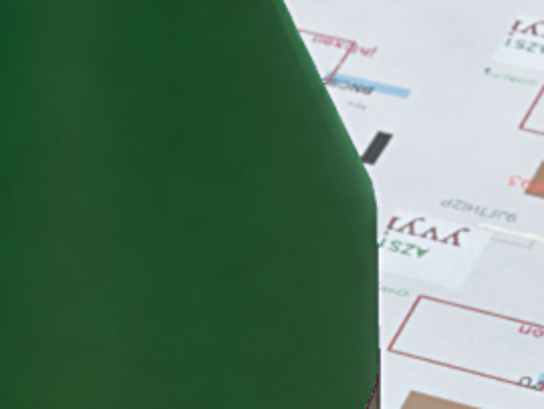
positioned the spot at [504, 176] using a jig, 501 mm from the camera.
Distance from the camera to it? 501 mm from the camera.
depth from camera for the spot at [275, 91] That's 326 mm.
